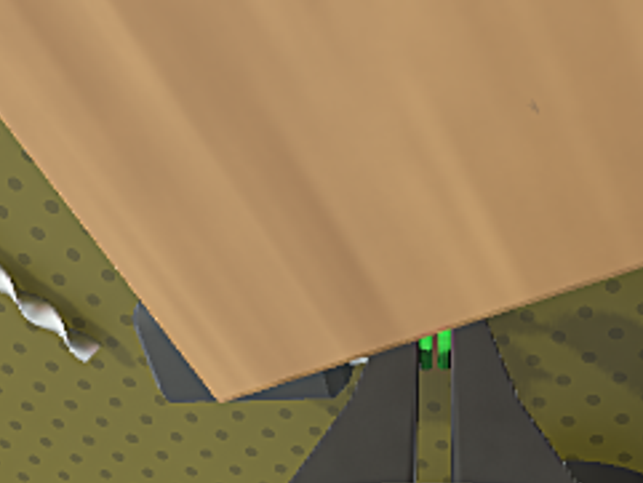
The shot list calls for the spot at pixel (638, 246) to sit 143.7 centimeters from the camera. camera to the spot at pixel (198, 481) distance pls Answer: 20.9 centimeters
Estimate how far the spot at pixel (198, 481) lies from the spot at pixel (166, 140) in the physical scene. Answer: 16.6 centimeters
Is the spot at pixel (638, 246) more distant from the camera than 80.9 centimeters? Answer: no
